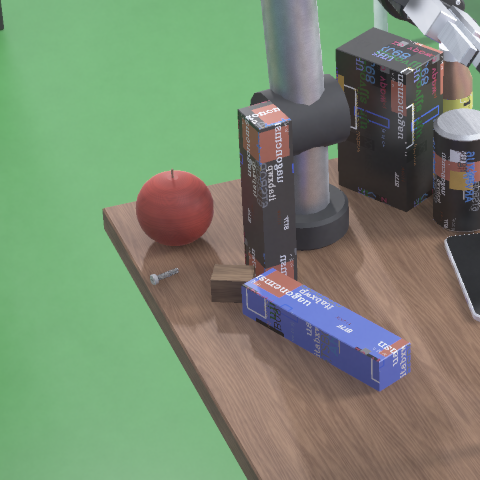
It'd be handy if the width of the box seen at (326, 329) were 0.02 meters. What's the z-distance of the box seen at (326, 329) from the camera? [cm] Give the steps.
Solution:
True size ~ 5.6 cm
Opposite edges: (312, 353), (339, 304)
Size in the image = sqrt((339 - 312)**2 + (353 - 304)**2) = 56 px
Focal length ~ 2110 px
Depth = focal length * true size / size in the image = 2110 * 5.6 / 56 = 211.0 cm
